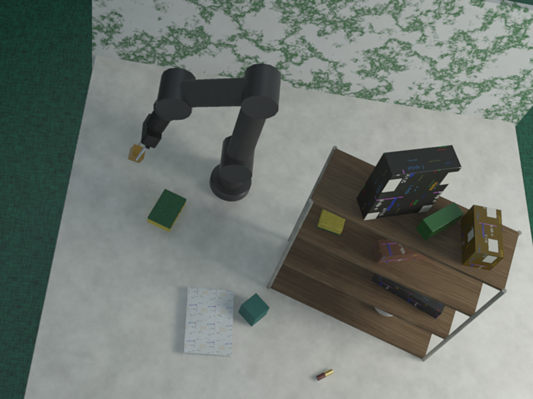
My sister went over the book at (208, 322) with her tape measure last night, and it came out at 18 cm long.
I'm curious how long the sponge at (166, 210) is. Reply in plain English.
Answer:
11 cm end to end.
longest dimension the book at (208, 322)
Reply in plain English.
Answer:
18 cm end to end.
